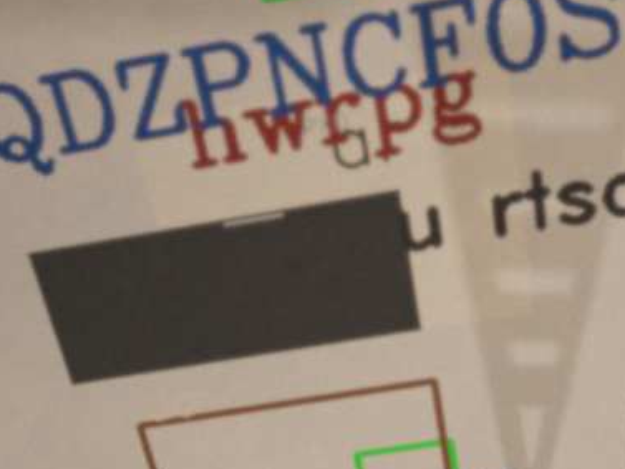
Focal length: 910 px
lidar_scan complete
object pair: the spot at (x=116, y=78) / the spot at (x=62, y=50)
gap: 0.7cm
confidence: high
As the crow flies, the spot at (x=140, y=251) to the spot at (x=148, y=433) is 2.7cm.
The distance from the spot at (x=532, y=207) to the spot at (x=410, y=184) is 1.6cm.
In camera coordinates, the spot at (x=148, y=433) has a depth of 12.7cm.
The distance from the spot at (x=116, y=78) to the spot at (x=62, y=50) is 0.7cm.
